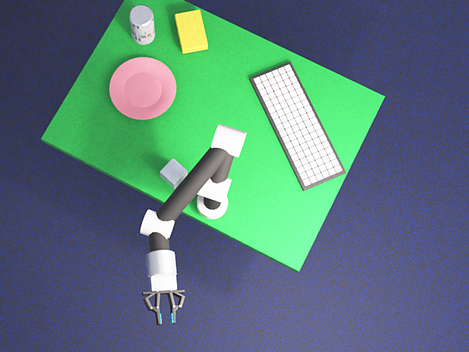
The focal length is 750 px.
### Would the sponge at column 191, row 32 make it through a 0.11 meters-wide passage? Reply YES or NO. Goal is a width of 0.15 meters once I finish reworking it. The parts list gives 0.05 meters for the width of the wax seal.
YES

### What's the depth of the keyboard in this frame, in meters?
2.07 meters

